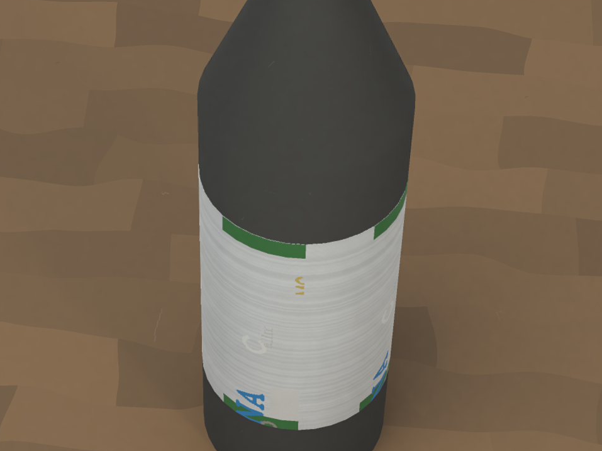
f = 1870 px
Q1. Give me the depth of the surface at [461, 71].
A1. Close to 93.1 cm.

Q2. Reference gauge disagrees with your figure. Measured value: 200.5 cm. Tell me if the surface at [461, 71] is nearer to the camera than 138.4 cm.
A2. no

